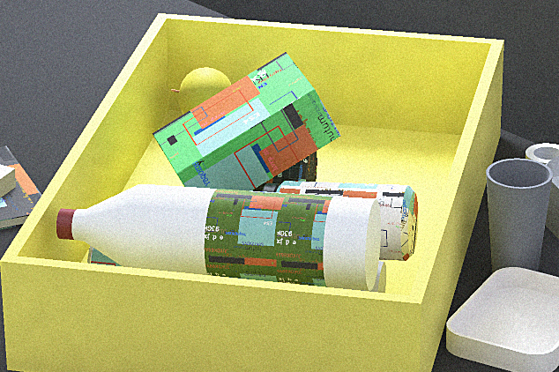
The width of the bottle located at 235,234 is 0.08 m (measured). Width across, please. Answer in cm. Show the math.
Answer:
Physical size = 8.0 cm (your figure)
There's nothing to calculate: the width is 8.0 cm.
